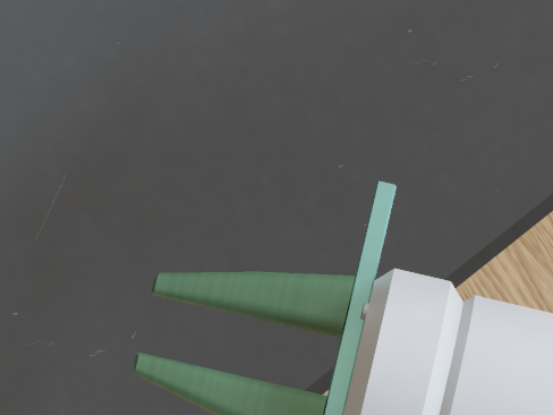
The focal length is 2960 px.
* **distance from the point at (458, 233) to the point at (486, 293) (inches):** 8.8
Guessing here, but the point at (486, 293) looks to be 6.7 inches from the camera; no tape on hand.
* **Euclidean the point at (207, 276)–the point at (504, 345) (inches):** 3.6
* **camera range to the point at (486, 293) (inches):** 54.8
